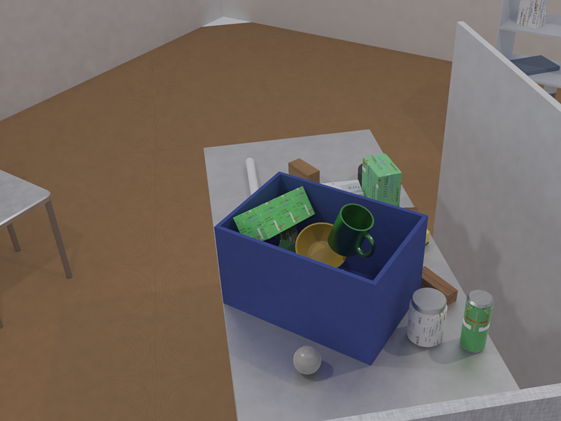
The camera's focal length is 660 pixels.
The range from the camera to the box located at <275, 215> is 1.44 metres.
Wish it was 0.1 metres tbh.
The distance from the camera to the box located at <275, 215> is 1.44 metres.
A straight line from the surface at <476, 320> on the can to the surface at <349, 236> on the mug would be 0.3 metres long.
